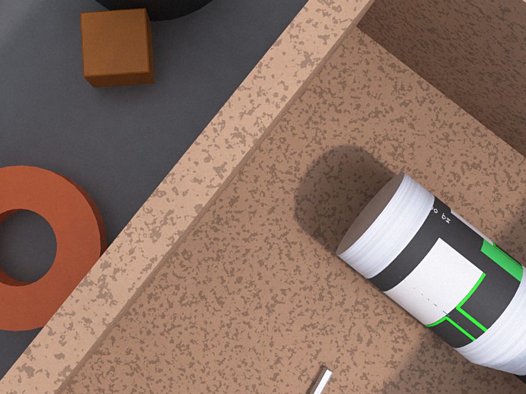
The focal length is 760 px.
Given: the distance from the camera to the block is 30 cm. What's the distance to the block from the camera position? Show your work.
Depth ≈ 30.0 cm (given)
So the depth is 30.0 cm.
